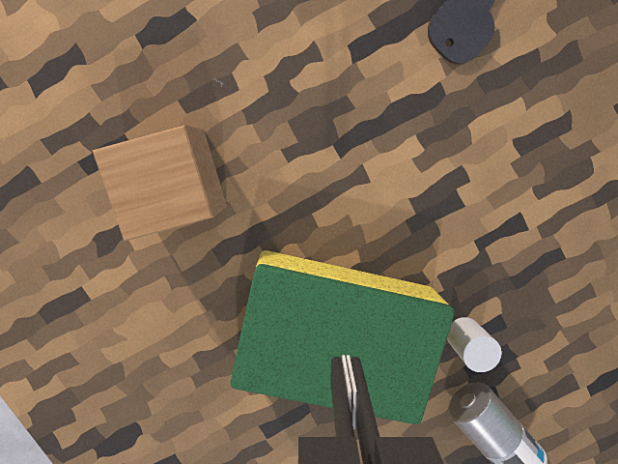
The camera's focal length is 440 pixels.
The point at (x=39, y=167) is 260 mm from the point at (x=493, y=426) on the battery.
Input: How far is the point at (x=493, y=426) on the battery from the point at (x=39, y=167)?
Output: 260 mm
